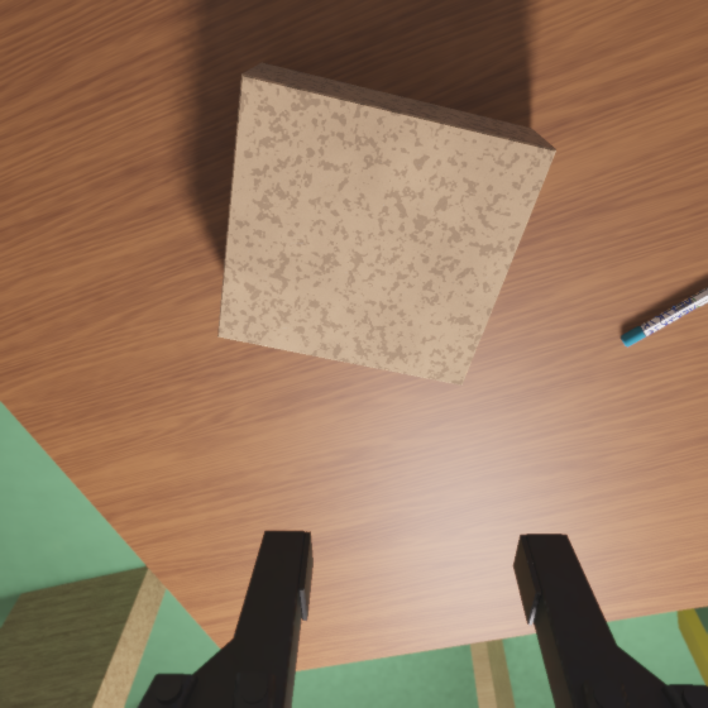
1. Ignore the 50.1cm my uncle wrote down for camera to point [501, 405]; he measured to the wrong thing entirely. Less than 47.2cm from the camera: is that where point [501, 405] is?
yes
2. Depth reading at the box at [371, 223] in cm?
28
